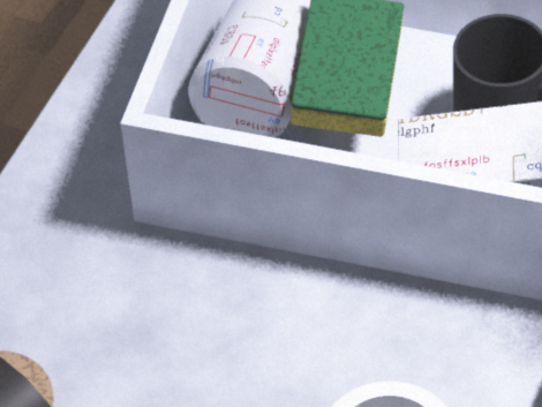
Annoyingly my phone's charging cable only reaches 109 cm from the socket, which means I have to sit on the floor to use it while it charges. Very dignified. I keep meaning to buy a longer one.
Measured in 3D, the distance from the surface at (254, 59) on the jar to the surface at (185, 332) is 22 cm.
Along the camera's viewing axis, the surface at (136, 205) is 234 cm out.
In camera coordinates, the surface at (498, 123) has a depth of 227 cm.
